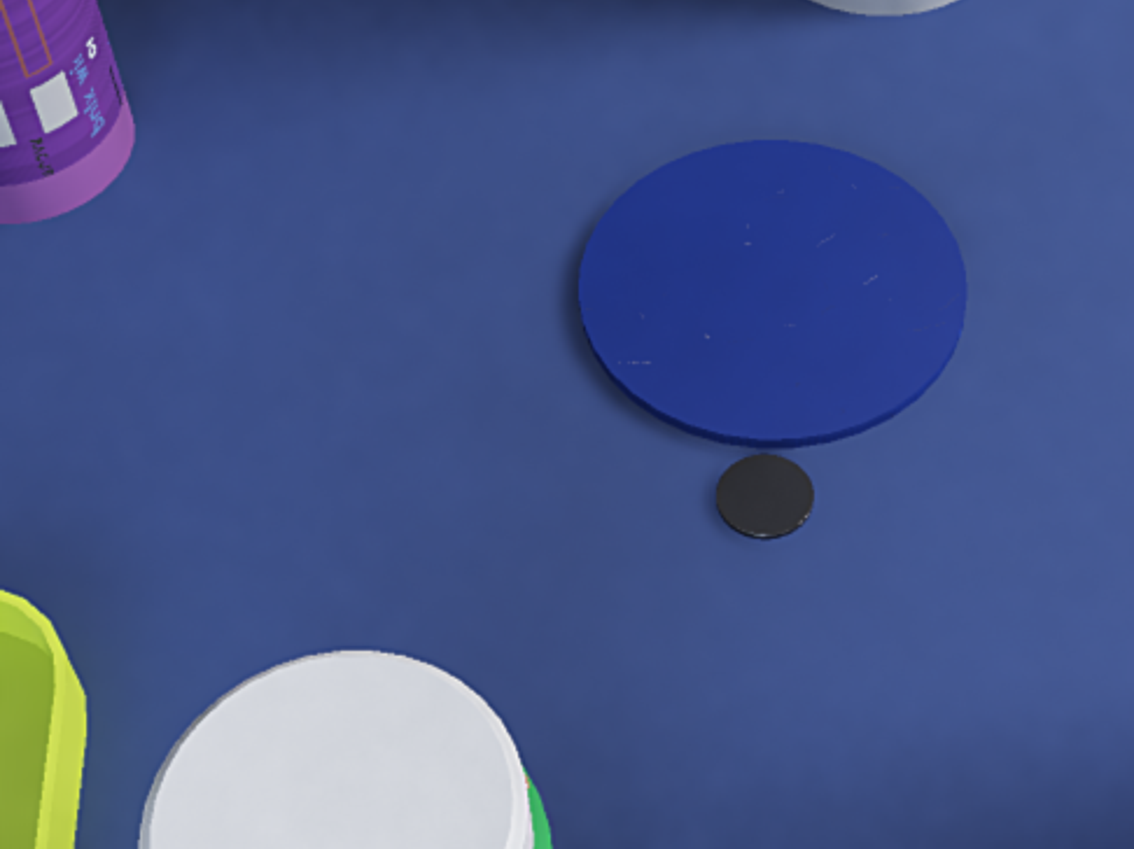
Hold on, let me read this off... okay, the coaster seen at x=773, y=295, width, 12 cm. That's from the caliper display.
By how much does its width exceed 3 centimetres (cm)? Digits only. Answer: 9
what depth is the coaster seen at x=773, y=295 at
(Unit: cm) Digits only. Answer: 67.3
